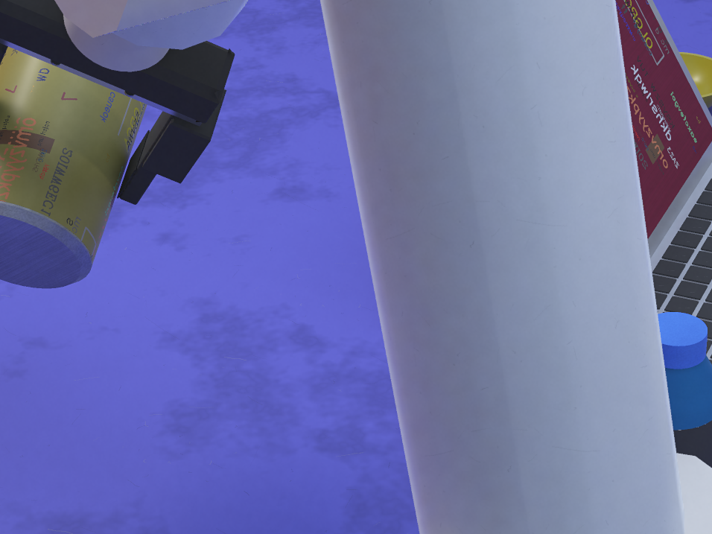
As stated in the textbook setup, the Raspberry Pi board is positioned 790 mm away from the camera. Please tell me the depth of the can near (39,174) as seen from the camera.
The distance from the camera to the can near (39,174) is 784 mm.
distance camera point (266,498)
The range from the camera to point (266,498) is 890 mm.
